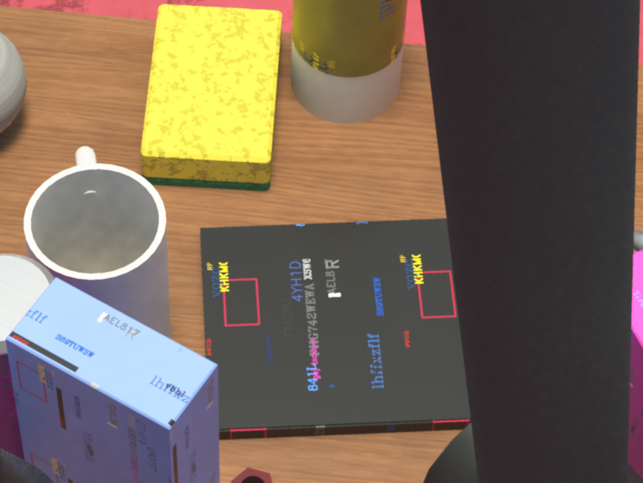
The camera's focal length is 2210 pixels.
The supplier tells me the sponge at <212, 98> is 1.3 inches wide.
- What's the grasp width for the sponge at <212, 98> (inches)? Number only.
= 1.3
